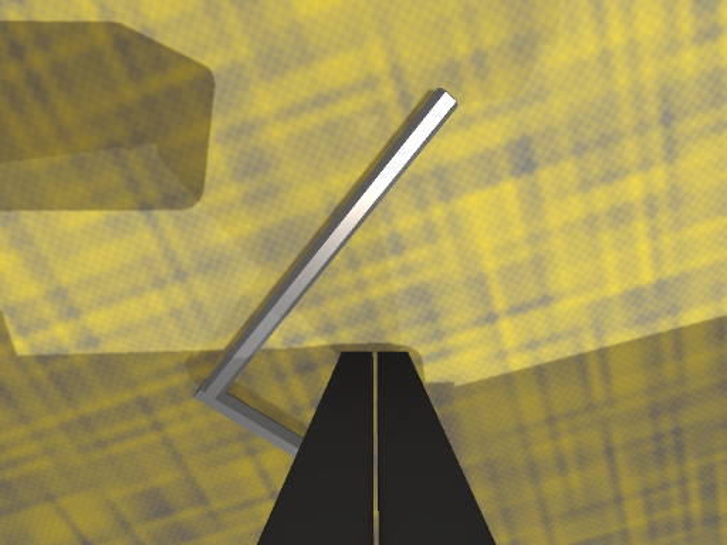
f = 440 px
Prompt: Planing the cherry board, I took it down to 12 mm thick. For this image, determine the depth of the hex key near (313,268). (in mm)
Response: Approx. 92 mm.

